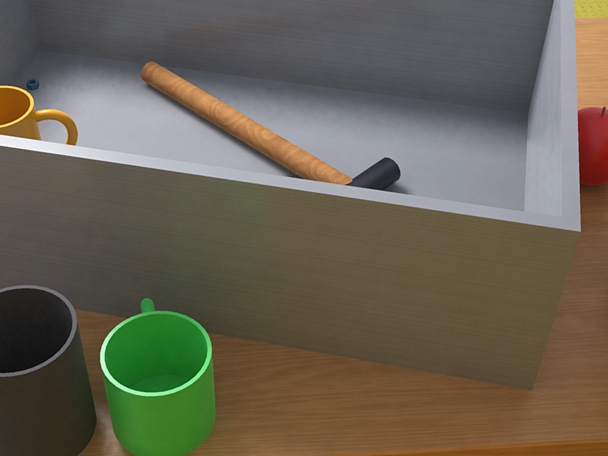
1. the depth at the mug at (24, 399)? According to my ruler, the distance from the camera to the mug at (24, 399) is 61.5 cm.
The stated value is 61.5 cm.
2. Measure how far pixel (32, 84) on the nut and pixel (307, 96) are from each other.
It comes to 31.1 cm.
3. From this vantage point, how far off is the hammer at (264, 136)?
The camera is 94.2 cm from the hammer at (264, 136).
